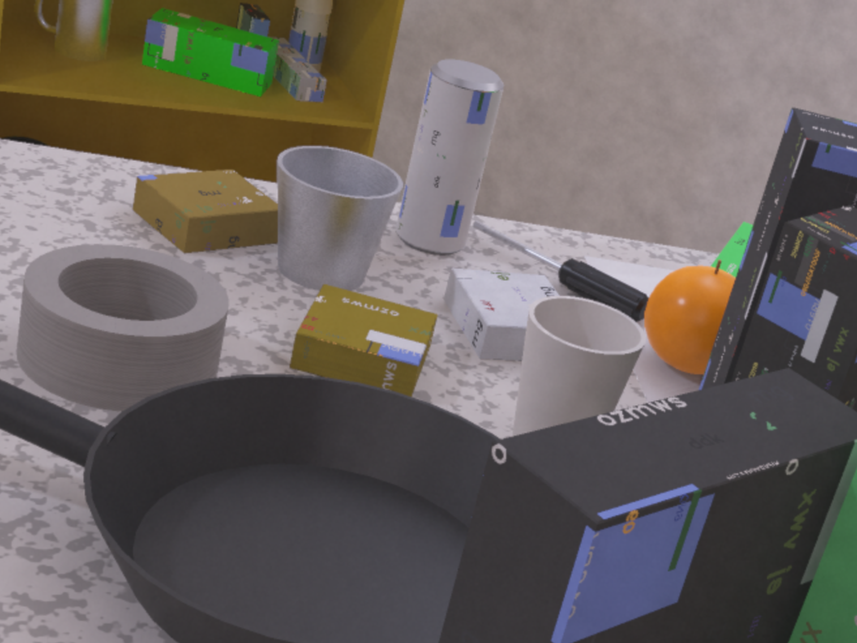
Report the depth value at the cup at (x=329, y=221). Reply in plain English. The cup at (x=329, y=221) is at a depth of 104.6 cm.
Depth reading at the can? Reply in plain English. The depth of the can is 114.1 cm.
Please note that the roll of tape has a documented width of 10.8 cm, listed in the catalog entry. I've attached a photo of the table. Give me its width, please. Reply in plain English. In reality, the roll of tape is 10.8 cm wide.
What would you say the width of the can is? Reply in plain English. The span of the can from edge to edge is 5.2 cm.
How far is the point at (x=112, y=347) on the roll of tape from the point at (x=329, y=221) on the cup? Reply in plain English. A straight line from the point at (x=112, y=347) on the roll of tape to the point at (x=329, y=221) on the cup would be 21.9 cm long.
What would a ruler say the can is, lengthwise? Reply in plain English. The overall length of the can works out to 14.1 cm.
